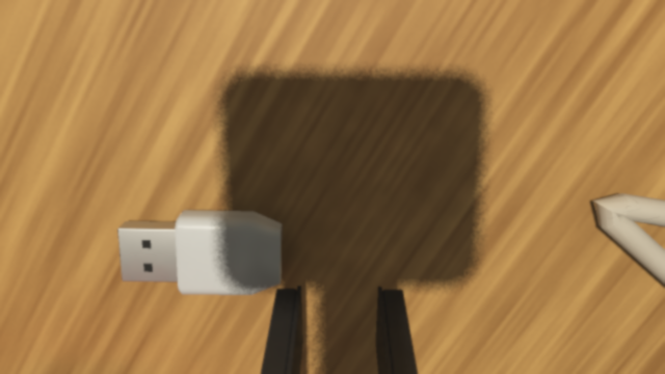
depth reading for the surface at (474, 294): 0.12 m
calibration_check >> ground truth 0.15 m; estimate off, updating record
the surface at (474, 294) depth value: 0.15 m
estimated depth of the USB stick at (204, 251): 0.13 m
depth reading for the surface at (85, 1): 0.12 m
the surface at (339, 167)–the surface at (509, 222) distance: 0.05 m
